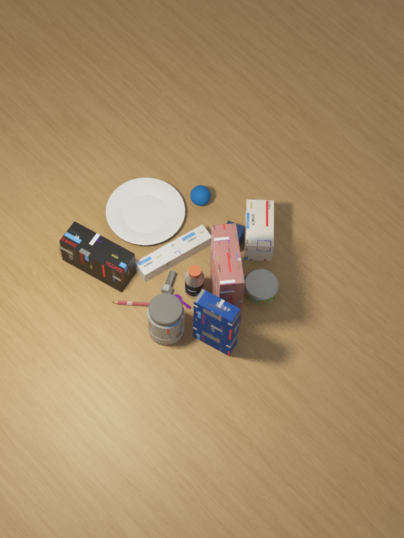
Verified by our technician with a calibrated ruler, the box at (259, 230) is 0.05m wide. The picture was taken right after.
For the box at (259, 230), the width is 0.05m.
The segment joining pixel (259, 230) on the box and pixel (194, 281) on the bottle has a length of 0.16m.
